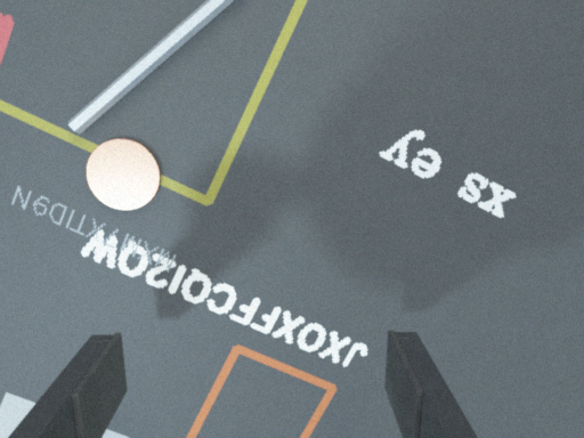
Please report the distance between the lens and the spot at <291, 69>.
13 centimetres
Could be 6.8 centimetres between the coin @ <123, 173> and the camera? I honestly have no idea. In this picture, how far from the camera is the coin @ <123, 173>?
13.3 centimetres
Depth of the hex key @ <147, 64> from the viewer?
12.4 centimetres
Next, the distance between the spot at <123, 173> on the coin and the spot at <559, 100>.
13.3 centimetres
